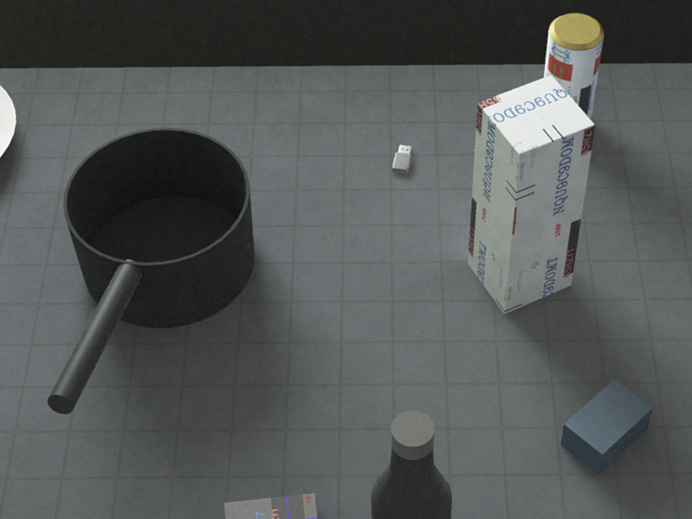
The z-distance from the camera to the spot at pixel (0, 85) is 157 centimetres.
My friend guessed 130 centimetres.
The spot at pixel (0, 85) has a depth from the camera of 157 centimetres.
